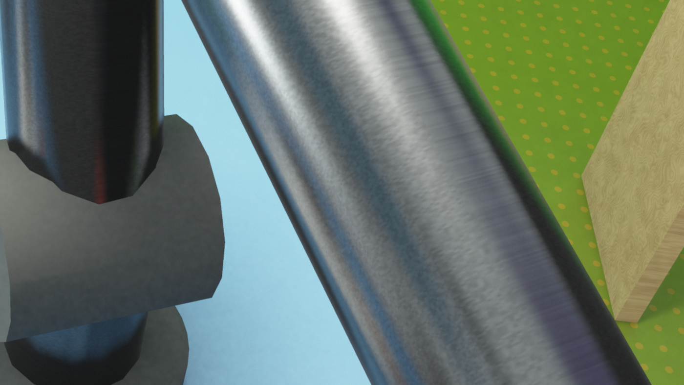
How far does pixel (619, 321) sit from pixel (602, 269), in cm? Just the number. 10.4
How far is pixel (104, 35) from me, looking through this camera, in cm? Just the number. 60.9
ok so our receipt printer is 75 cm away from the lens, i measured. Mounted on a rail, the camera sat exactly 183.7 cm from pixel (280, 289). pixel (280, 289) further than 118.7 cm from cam Yes
